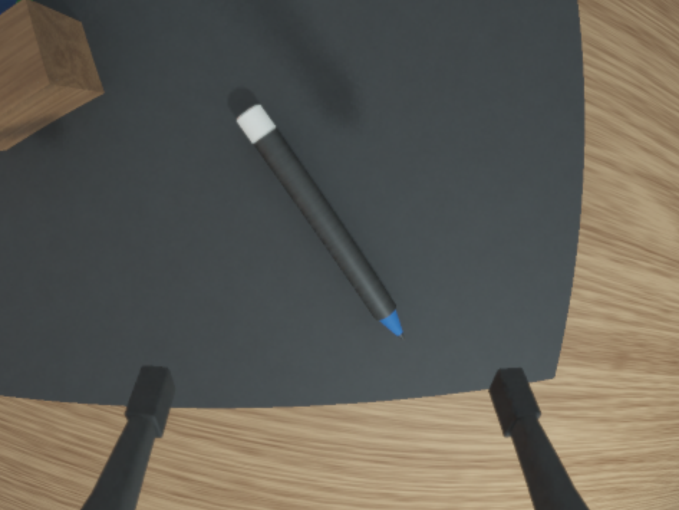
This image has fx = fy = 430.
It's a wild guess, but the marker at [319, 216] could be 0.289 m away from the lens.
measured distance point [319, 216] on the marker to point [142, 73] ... 0.118 m
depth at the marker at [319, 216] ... 0.208 m
